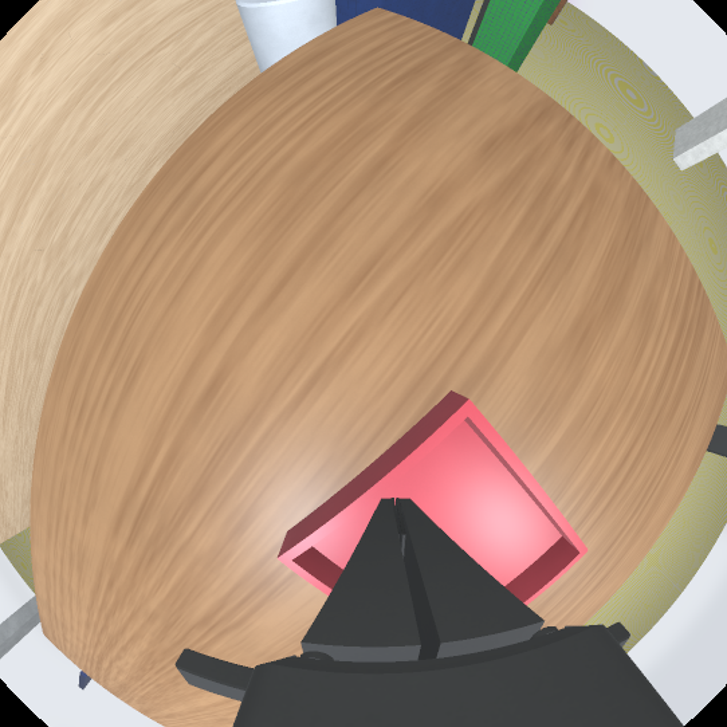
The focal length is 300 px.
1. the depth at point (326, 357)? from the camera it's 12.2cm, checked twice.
12.2cm
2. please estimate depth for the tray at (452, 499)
about 12.4cm
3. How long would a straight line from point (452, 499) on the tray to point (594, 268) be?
about 13.8cm
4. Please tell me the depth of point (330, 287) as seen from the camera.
about 12cm
